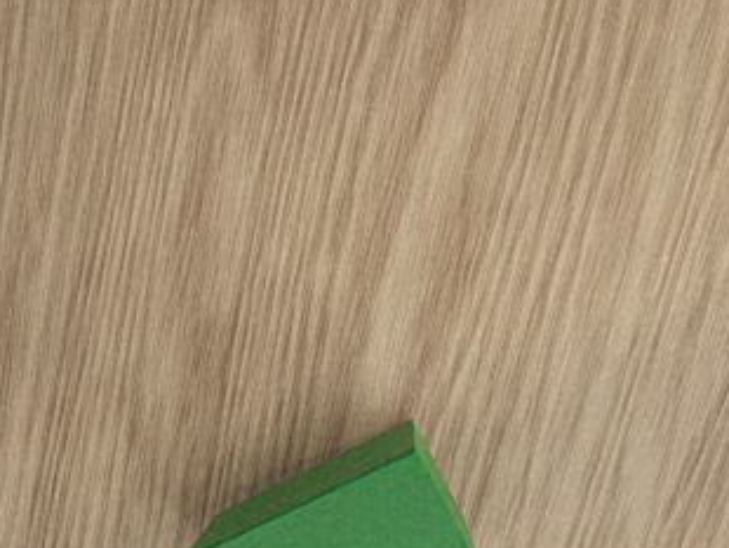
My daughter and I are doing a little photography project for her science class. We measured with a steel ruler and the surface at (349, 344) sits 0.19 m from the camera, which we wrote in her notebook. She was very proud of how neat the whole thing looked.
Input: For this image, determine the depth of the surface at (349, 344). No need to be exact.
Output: 0.19 m
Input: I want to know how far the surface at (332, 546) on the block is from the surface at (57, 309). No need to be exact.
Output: 0.13 m
